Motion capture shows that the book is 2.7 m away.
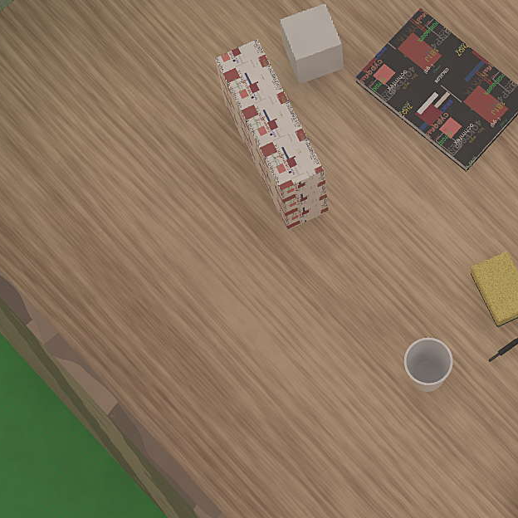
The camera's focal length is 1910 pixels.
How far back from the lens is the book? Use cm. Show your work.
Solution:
Depth = 270.0 cm (as stated)
So the depth is 270.0 cm.
